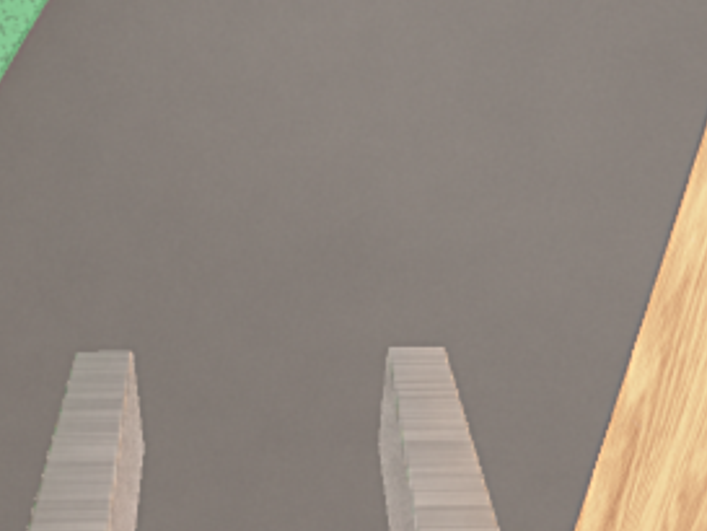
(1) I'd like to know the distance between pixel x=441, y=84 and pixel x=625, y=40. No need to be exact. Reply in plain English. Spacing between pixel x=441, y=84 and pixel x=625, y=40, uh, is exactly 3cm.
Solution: I get 3cm.
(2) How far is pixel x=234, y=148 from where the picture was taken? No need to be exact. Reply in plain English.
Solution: 17cm.
